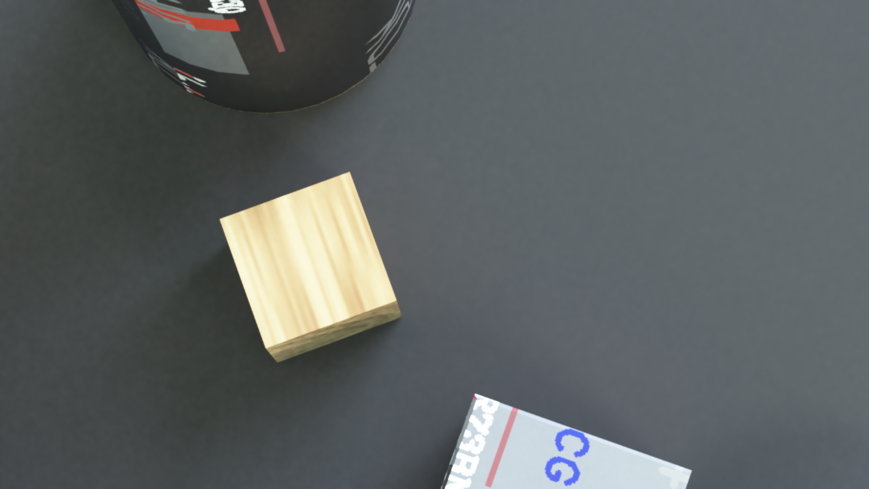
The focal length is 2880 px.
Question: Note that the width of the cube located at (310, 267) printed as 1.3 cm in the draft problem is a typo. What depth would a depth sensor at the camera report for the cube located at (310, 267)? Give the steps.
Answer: True span: about 2.8 cm
Endpoints: (245, 291), (376, 244)
Span in pixels = sqrt((376 - 245)^2 + (291 - 244)^2) = 139 px
Distance from the camera = focal length * true span / span in pixels = 2880 * 2.8 / 139 = 58.0 cm
